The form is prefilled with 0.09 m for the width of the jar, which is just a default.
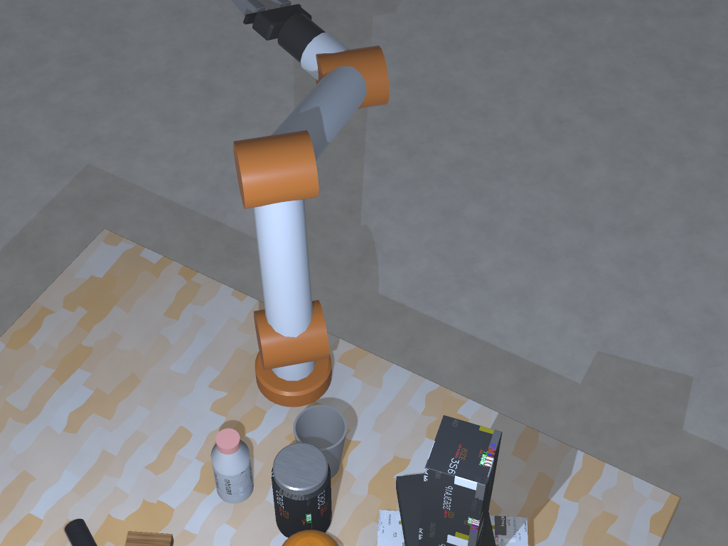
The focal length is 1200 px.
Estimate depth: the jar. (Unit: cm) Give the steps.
Real span ≈ 6.9 cm
Edges: (273, 492), (330, 486)
Span in pixels = √((330 - 273)² + (492 - 486)²) = 57 px
Distance = focal length × real span / span in pixels = 1200 × 6.9 / 57 = 145.3 cm
